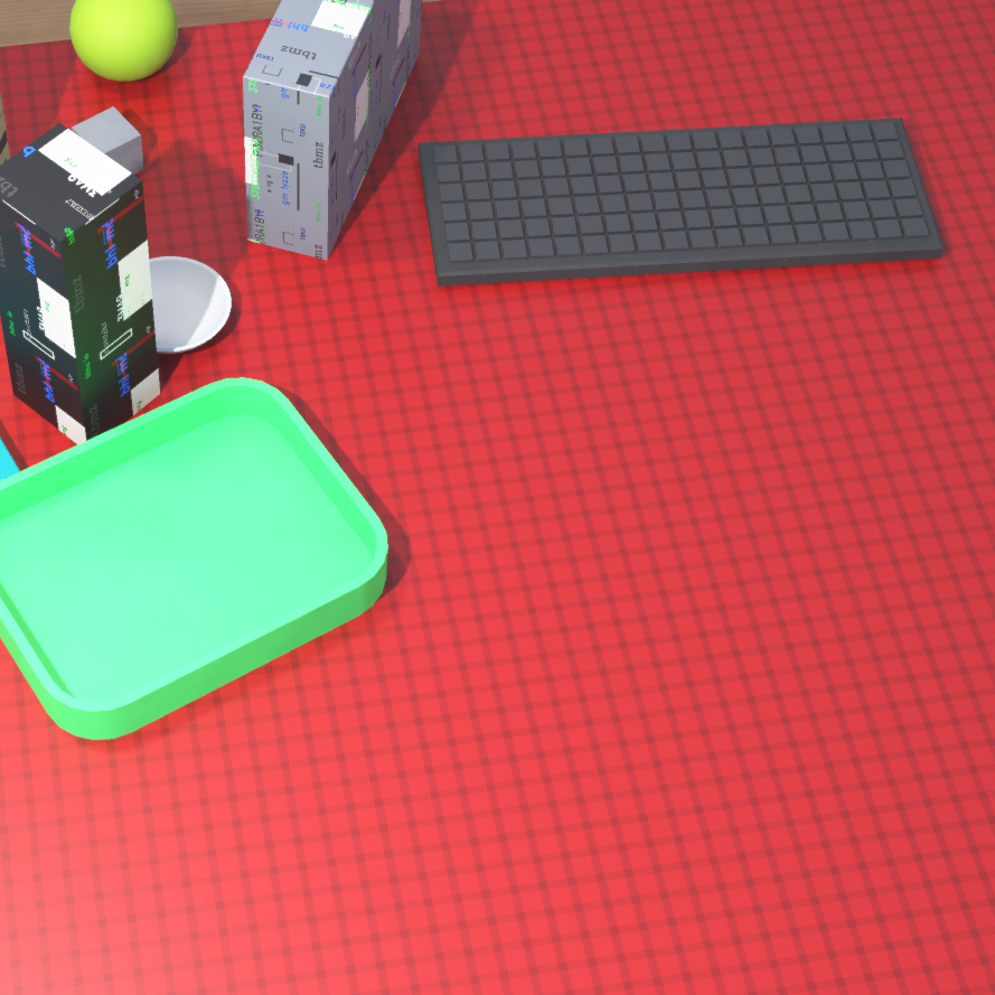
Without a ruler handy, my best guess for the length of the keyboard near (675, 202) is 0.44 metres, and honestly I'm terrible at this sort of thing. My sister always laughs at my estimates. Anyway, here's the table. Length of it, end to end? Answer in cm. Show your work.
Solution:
Distance ~ 159.9 cm
Edges: (426, 214), (924, 187)
Span in pixels = sqrt((924 - 426)**2 + (214 - 187)**2) = 499 px
Focal length ~ 2240 px
Physical span = distance * span in pixels / focal length = 159.9 * 499 / 2240 = 35.6 cm
